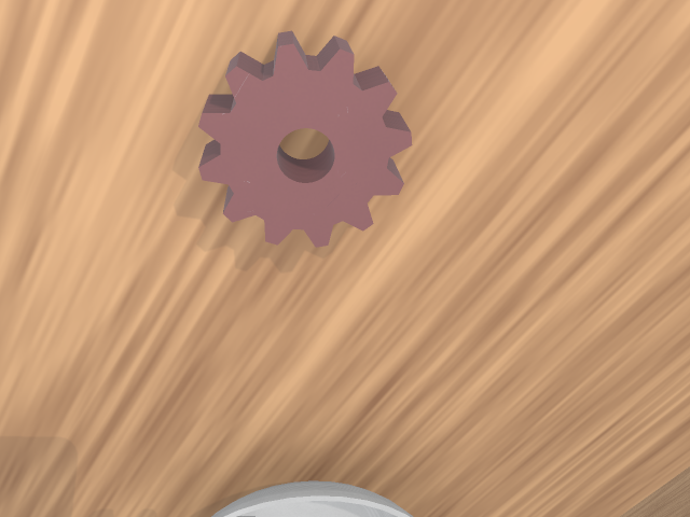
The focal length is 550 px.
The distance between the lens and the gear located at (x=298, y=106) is 133 mm.
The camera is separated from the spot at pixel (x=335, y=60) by 128 mm.
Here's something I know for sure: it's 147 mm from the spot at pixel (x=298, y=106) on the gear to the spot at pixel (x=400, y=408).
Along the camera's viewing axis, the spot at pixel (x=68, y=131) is 161 mm out.
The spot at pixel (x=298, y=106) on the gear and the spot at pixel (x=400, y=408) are 147 mm apart.
